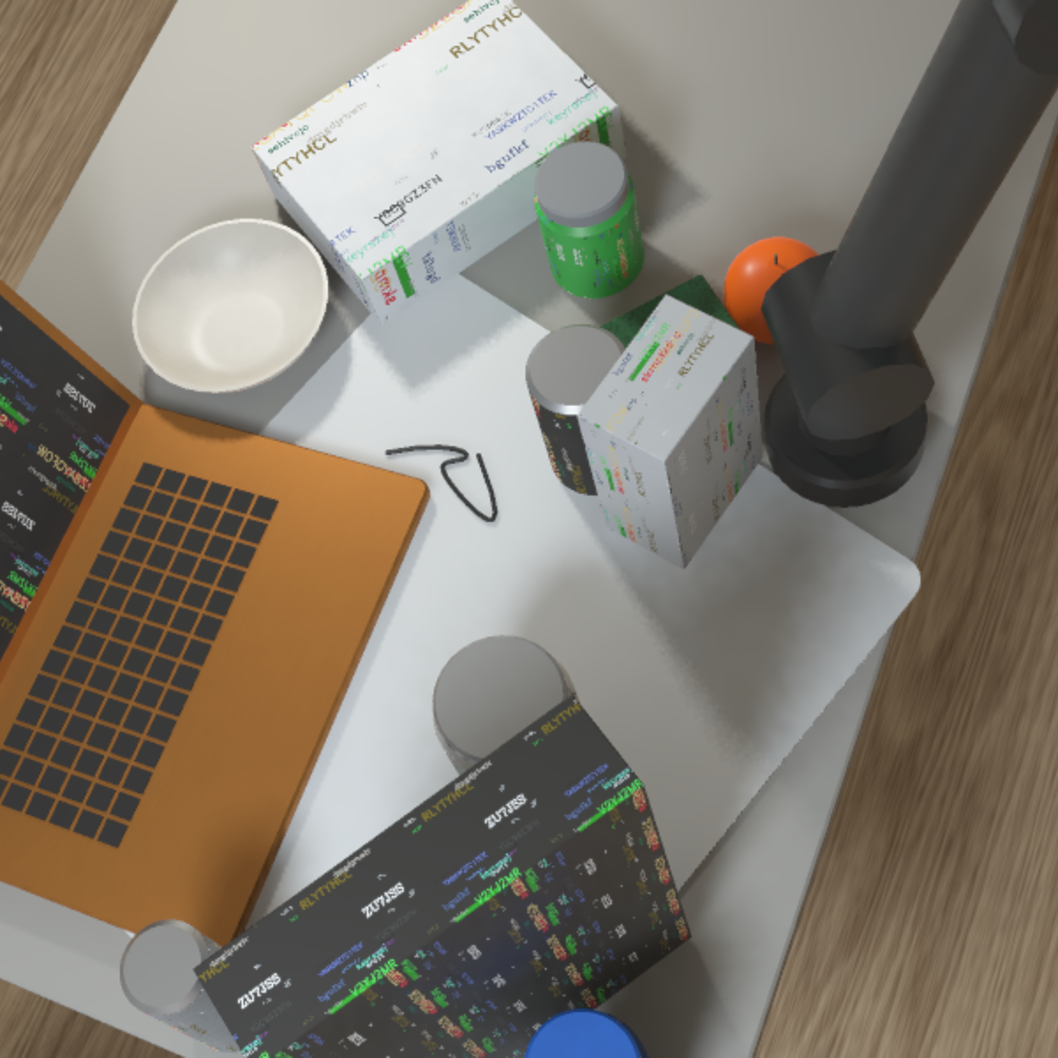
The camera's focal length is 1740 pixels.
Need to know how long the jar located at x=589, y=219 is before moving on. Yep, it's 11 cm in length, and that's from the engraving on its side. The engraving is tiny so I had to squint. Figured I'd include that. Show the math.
Actual size = 11.0 cm (given)
Answer: 11.0 cm
